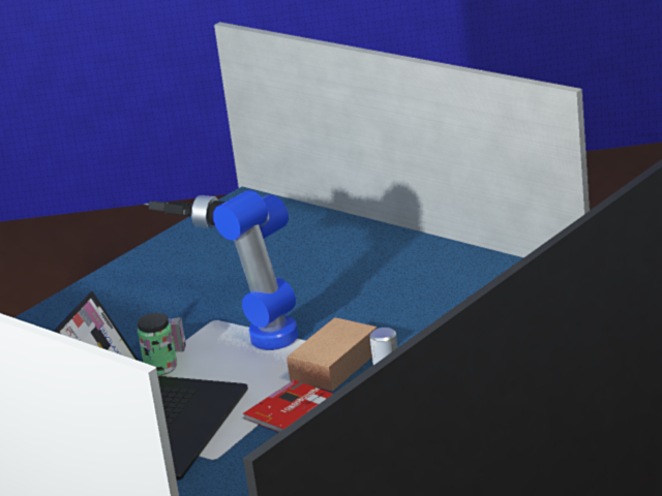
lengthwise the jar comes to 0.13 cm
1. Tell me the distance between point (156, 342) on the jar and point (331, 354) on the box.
~0.38 m
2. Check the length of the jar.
I think there's been a mix-up: it looks like 0.13 m, not 0.13 cm.
